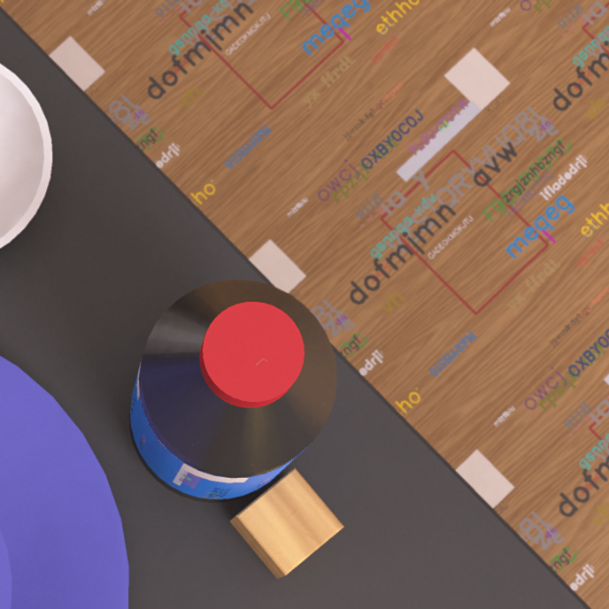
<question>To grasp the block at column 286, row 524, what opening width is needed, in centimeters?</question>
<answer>It measures about 3 cm.</answer>
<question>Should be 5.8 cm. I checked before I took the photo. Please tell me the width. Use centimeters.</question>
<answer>5.8 cm wide.</answer>
